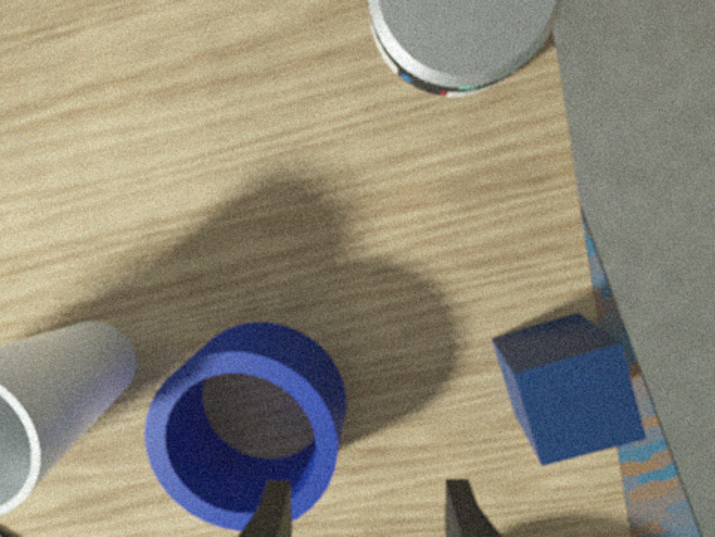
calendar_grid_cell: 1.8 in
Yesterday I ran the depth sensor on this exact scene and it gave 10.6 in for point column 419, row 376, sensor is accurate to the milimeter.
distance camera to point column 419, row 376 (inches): 10.6
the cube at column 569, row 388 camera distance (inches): 8.4
